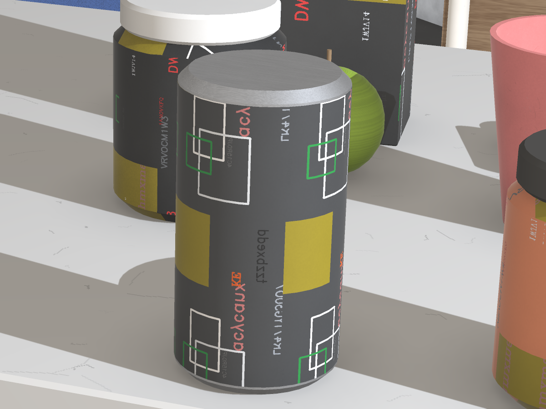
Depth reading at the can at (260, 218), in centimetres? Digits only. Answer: 61.1
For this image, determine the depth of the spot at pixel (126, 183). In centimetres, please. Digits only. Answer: 81.7
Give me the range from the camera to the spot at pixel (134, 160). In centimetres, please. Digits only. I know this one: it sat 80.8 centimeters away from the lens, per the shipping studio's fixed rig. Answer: 80.8
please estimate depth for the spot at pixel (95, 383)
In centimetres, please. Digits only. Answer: 64.5
